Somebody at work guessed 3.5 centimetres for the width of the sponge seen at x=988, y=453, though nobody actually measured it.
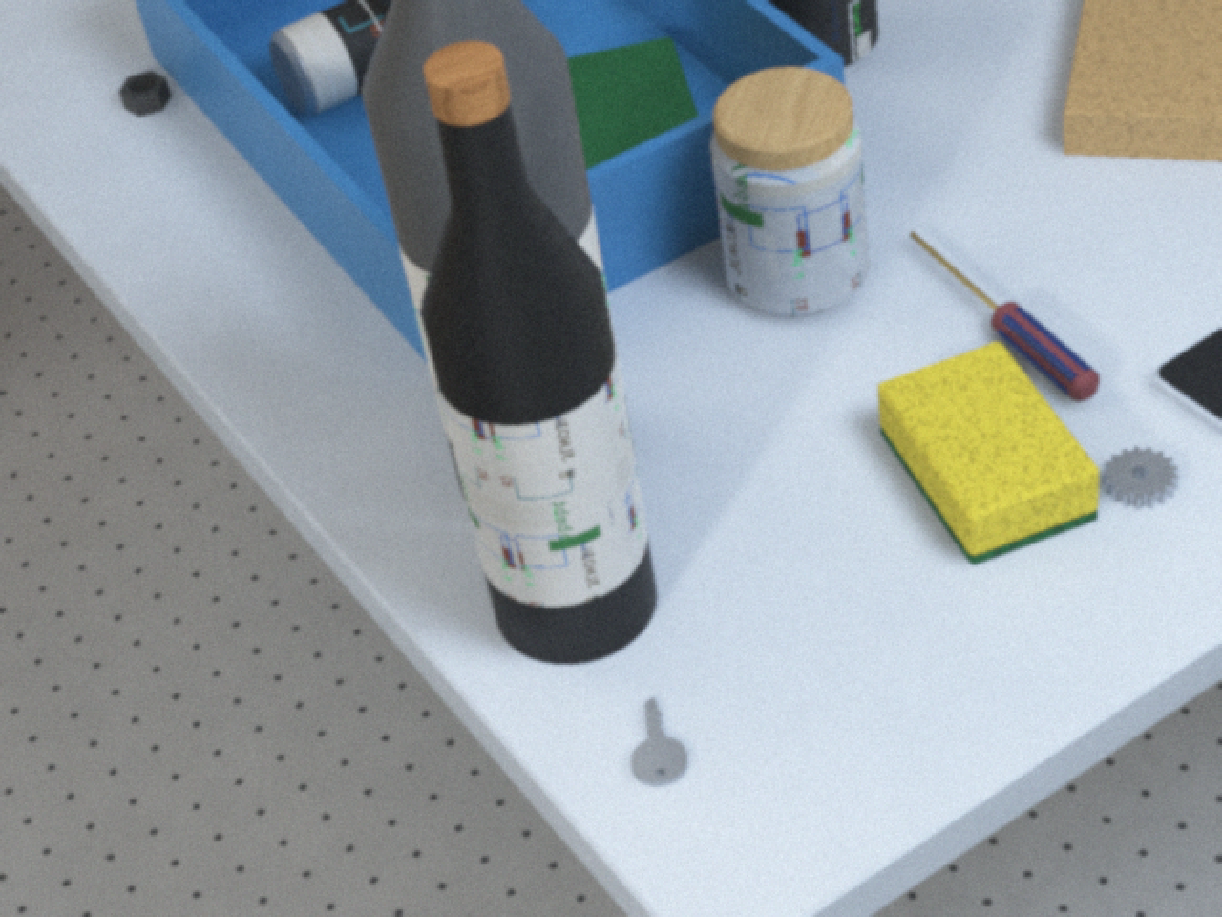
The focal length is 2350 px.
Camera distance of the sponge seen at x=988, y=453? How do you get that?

Real size ~ 7.2 cm
Edges: (922, 495), (1051, 407)
Apparent size = sqrt((1051 - 922)**2 + (495 - 407)**2) = 156 px
Depth = focal length * real size / apparent size = 2350 * 7.2 / 156 = 108.5 cm
